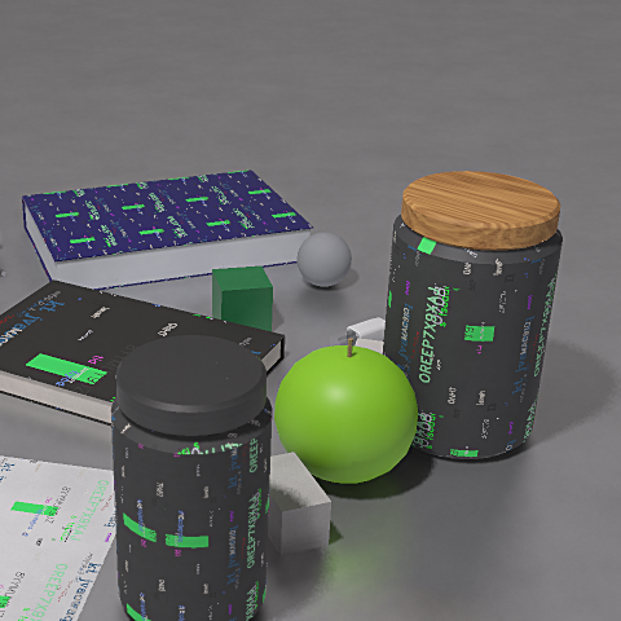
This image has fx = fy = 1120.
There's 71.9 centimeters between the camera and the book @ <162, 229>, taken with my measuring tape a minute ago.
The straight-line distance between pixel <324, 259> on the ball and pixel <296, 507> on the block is 24.8 centimeters.
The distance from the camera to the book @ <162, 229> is 71.9 centimeters.
